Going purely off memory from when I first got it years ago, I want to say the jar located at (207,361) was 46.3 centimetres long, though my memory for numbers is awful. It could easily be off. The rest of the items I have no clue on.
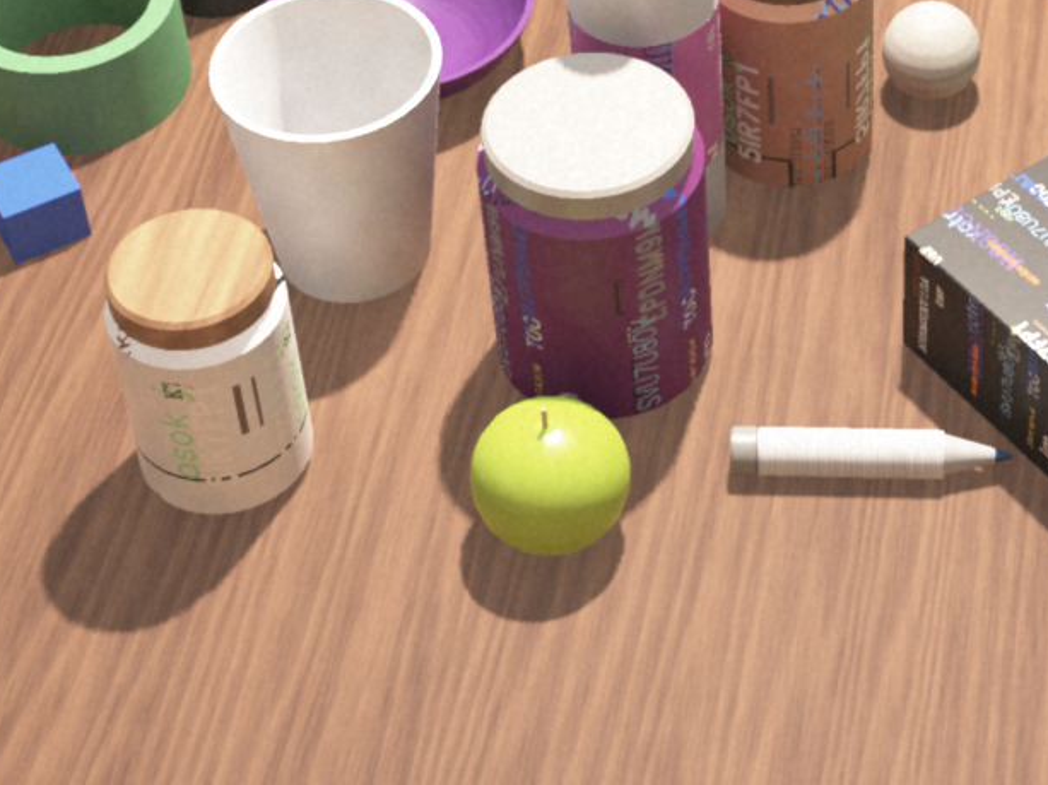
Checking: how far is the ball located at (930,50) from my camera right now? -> 128.2 centimetres.
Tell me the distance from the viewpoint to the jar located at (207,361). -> 108.7 centimetres.
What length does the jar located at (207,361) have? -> 11.8 centimetres.
